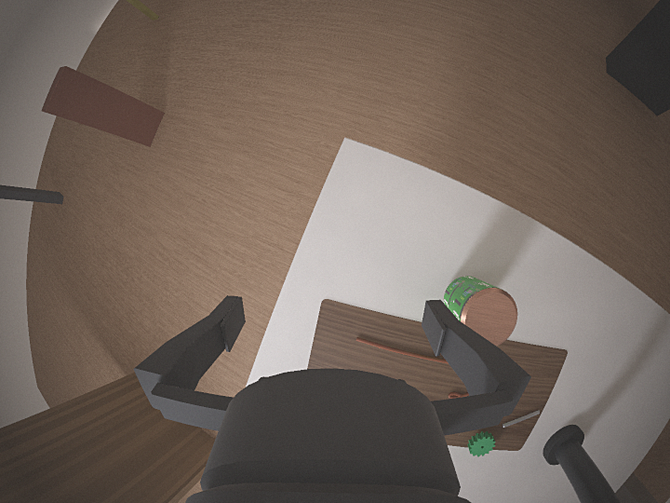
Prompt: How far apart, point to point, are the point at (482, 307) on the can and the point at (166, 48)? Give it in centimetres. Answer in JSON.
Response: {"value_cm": 251.4}

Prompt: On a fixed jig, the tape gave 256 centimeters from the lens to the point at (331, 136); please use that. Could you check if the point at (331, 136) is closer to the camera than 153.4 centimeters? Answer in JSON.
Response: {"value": false}

